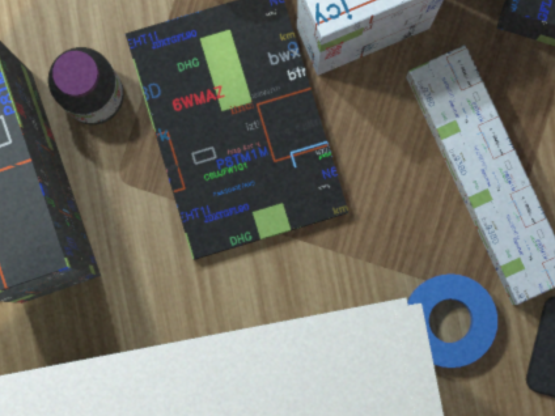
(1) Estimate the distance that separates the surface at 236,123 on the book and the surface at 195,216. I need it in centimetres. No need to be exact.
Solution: 7 cm or so.
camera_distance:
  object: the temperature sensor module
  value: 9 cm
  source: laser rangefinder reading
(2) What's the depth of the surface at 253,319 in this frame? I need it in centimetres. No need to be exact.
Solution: Approximately 135 cm.
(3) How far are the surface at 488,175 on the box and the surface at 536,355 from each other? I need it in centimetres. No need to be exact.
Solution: Close to 14 cm.
